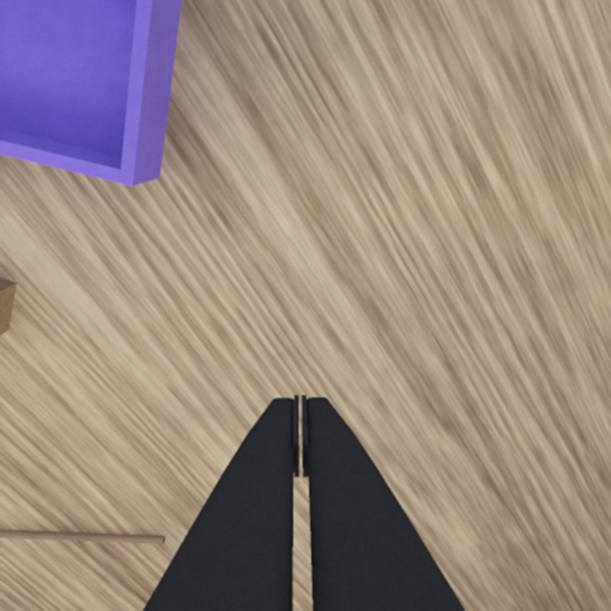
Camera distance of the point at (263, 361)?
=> 258 millimeters
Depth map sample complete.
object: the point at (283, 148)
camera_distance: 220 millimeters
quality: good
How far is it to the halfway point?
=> 110 millimeters
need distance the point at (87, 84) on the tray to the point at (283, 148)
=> 93 millimeters
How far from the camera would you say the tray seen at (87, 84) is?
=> 207 millimeters
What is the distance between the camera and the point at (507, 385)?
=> 266 millimeters
